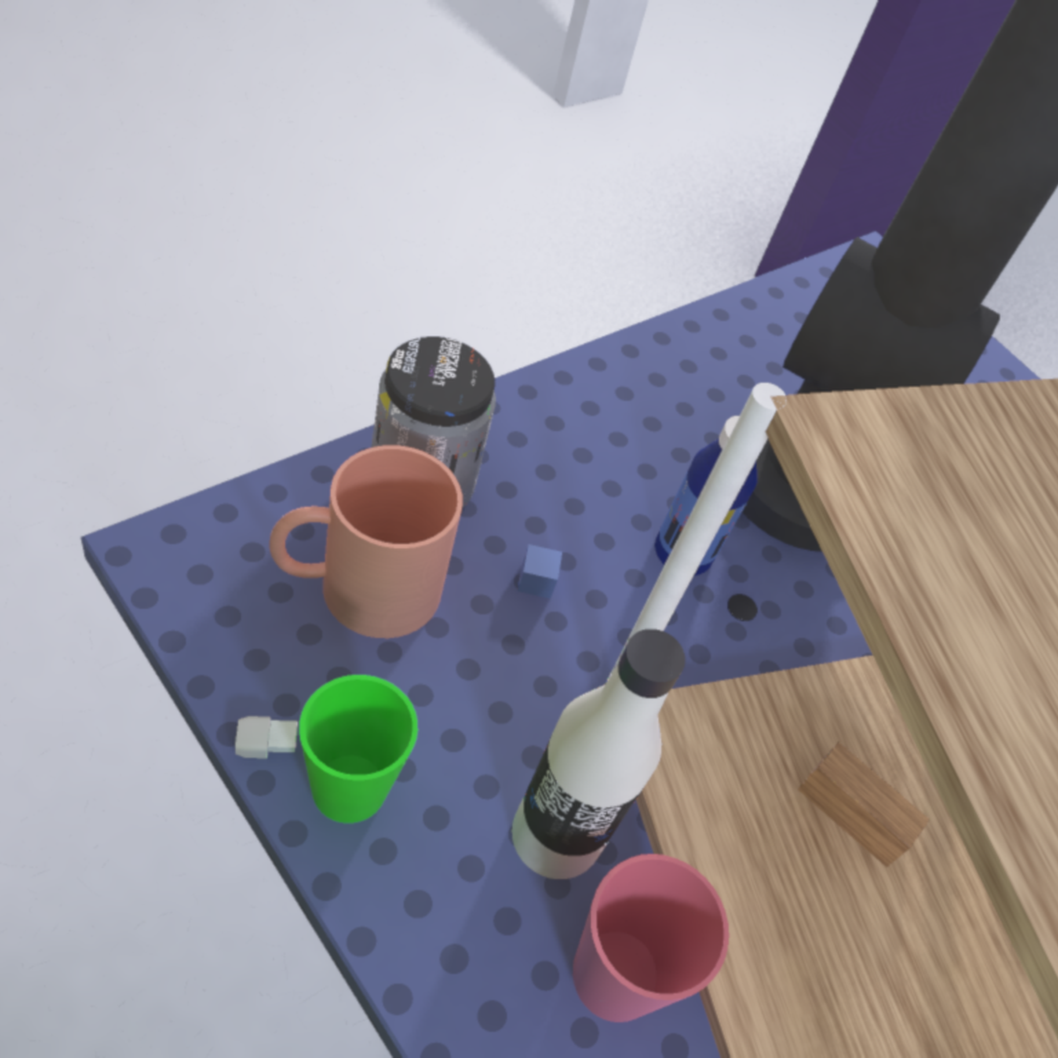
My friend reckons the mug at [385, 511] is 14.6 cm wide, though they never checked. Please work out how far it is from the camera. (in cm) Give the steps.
Real size ≈ 12.4 cm
Edge pixels: (326, 598), (451, 472)
Size in pixels = √((451 - 326)² + (598 - 472)²) = 177 px
Focal length ≈ 1110 px
Depth = focal length · real size / size in pixels = 1110 · 12.4 / 177 = 77.8 cm
